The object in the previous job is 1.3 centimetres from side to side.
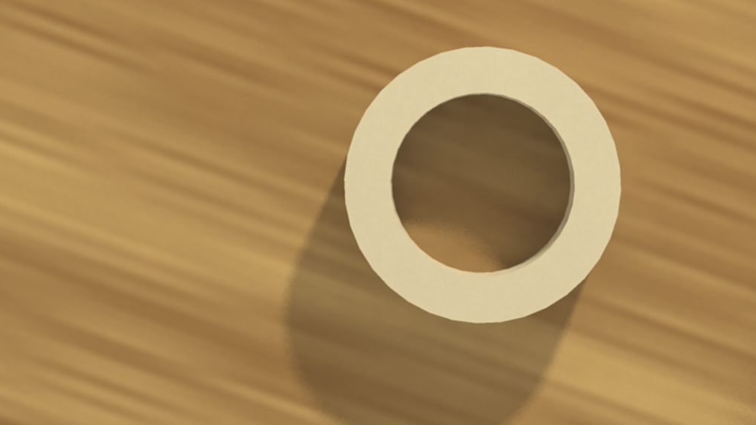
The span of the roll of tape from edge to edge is 4.8 centimetres.
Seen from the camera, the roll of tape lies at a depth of 58.8 centimetres.
